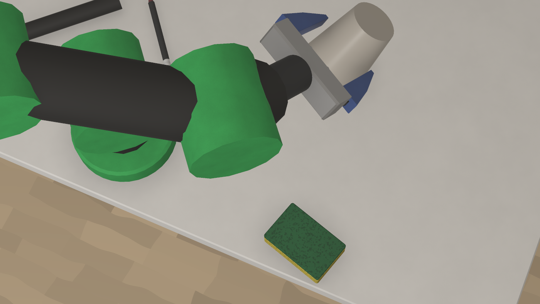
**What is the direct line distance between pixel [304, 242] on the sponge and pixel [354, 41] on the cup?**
0.3 m

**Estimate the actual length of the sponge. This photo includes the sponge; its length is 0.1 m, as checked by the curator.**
0.1 m

